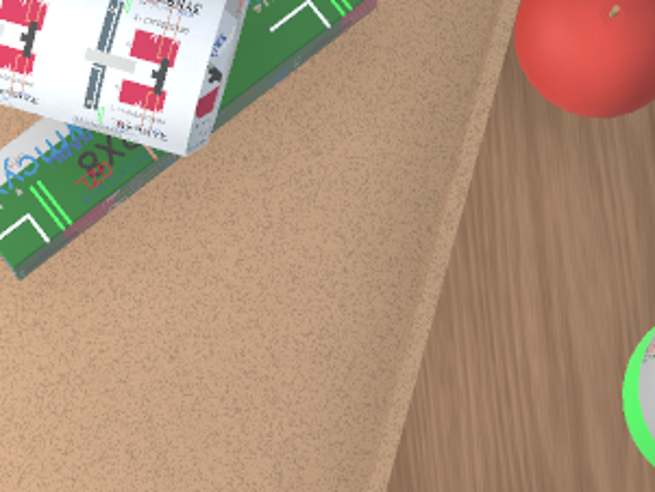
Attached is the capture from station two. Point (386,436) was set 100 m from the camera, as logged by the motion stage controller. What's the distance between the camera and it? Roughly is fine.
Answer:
That 100 m doesn't fit this picture. I'd estimate 100cm.
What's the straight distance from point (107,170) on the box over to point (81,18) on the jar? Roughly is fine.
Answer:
about 9cm
